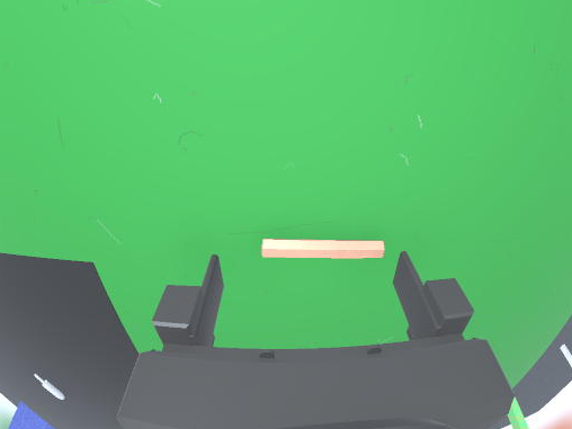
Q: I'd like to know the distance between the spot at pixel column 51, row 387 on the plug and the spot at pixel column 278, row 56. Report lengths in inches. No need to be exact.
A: A string stretched from the spot at pixel column 51, row 387 on the plug to the spot at pixel column 278, row 56 would measure 17 inches.
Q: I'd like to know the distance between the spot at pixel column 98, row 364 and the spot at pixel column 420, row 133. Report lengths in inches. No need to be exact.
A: As the crow flies, the spot at pixel column 98, row 364 to the spot at pixel column 420, row 133 is 12 inches.
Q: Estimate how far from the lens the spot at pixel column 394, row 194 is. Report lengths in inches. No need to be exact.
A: Measured from the camera, the spot at pixel column 394, row 194 is 5 inches away.
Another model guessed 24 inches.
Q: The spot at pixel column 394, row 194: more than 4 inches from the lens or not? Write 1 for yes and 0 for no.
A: 1
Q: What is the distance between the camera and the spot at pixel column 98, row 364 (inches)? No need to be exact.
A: The depth of the spot at pixel column 98, row 364 is 8 inches.
